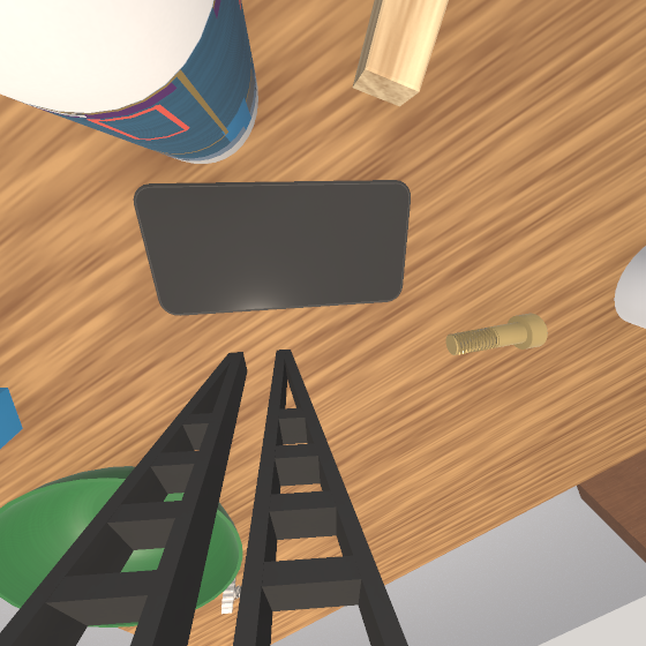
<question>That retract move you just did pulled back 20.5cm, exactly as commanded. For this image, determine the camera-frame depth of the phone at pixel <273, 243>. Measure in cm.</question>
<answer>16.9cm</answer>
